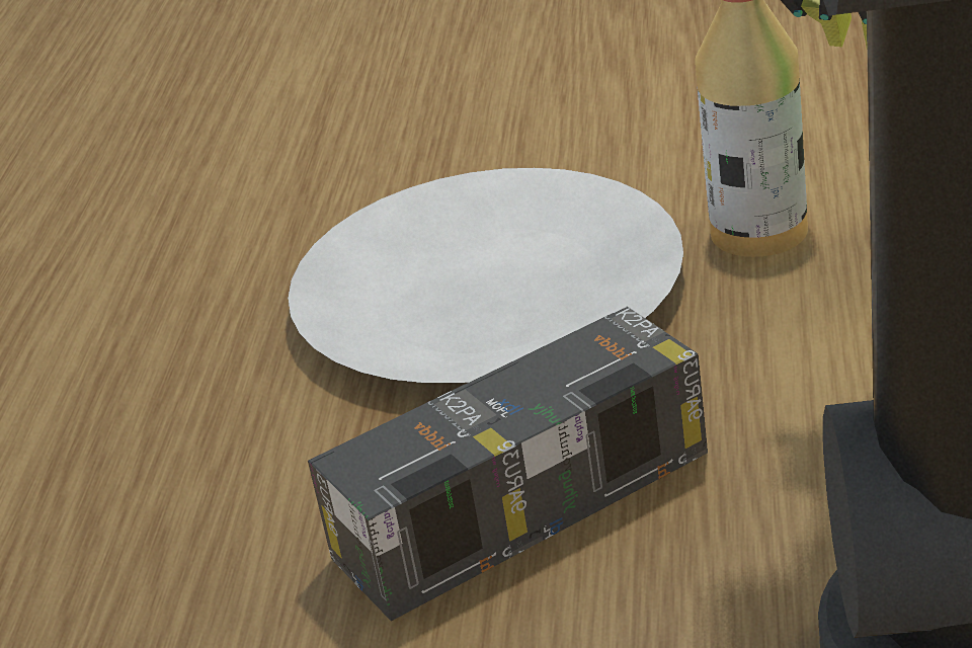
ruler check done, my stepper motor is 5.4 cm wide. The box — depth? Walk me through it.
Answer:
Actual size ≈ 9.4 cm
Endpoints: (477, 379), (552, 534)
Size in the image = √((552 - 477)² + (534 - 379)²) = 172 px
Focal length ≈ 1920 px
Distance = focal length × actual size / size in the image = 1920 × 9.4 / 172 = 104.9 cm
